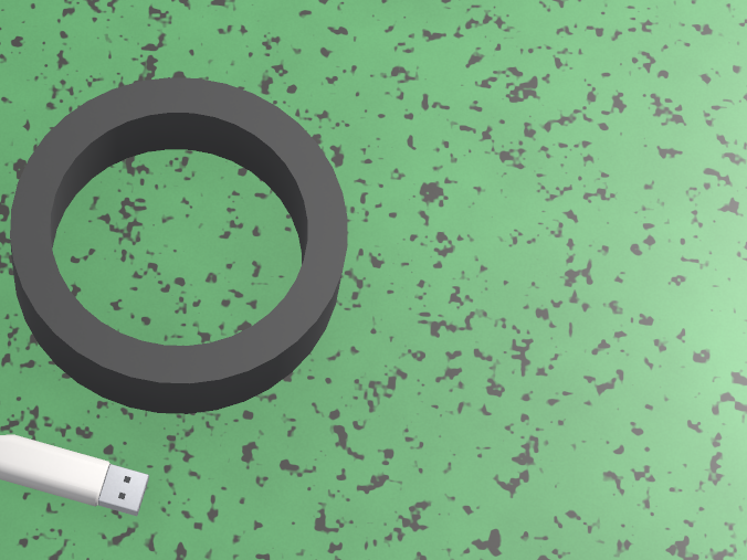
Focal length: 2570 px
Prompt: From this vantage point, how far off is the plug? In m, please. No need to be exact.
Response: I'd estimate 0.75 m.

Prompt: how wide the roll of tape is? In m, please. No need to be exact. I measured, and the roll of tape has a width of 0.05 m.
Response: Using the given value, 0.05 m.

